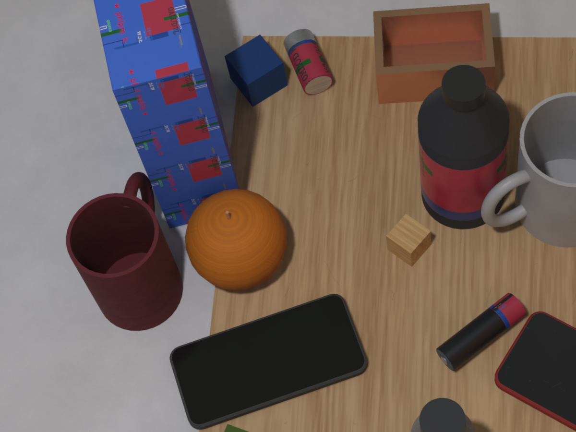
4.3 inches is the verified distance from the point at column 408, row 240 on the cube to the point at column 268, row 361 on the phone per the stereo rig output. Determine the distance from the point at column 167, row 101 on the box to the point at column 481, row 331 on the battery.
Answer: 8.7 inches.
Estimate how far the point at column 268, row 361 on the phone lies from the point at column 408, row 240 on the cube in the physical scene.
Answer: 4.3 inches.
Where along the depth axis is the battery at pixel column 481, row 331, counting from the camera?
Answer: 31.4 inches.
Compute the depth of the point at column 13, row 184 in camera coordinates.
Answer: 35.2 inches.
